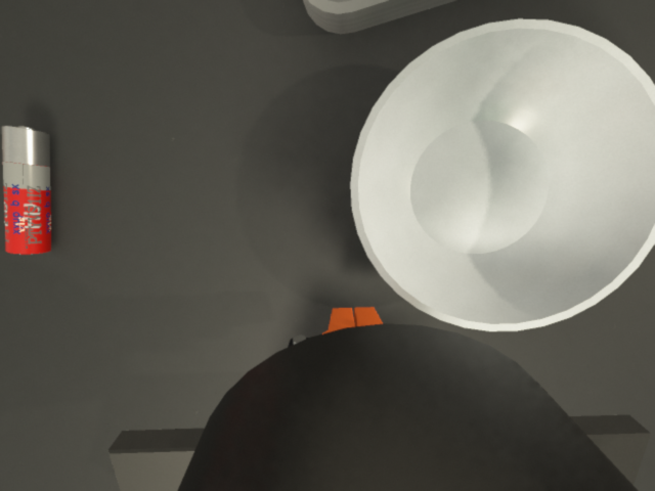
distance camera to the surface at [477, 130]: 0.142m
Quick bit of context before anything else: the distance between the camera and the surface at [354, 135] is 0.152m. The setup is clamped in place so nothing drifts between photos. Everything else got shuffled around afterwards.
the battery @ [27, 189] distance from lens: 0.161m
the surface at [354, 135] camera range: 0.152m
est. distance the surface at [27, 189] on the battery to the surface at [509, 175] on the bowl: 0.239m
